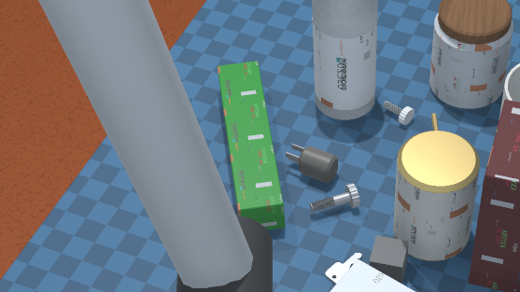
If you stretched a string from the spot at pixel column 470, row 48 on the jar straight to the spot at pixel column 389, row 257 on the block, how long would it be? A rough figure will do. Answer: 24 centimetres
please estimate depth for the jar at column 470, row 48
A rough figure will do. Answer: 108 centimetres
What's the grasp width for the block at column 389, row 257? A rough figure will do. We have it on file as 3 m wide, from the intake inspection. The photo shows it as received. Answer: 3 m can't be right. It looks like about 3 centimetres.
